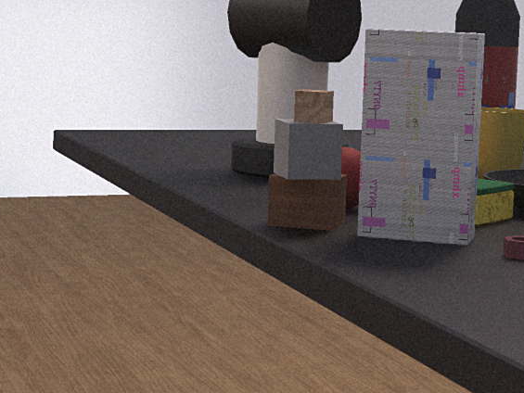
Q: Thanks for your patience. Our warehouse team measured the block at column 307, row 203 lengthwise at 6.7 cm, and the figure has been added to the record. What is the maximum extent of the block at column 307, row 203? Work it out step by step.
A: Real size ~ 6.7 cm (your figure)
No estimate is needed, so the answer is 6.7 cm.
